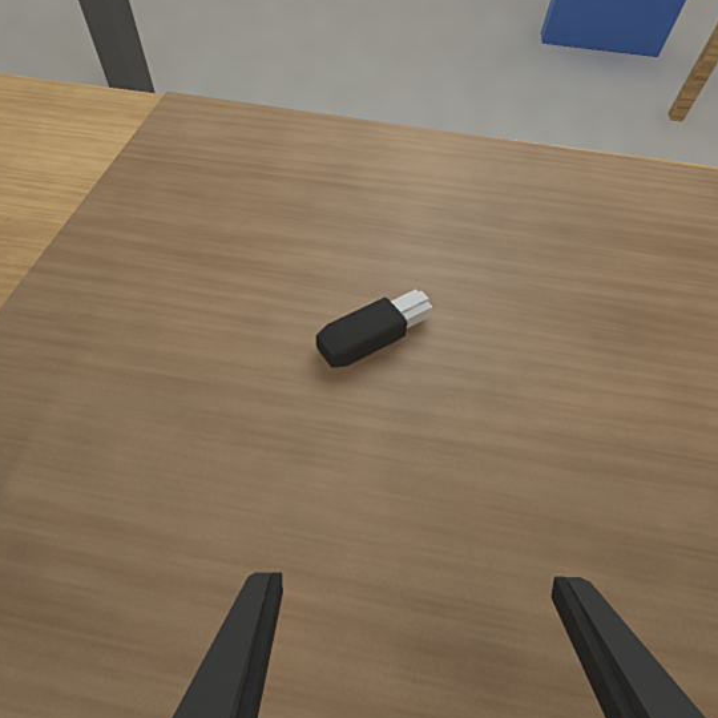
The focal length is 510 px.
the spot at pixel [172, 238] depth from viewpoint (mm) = 247
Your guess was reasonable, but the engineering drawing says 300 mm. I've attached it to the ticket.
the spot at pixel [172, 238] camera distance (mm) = 300
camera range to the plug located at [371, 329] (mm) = 249
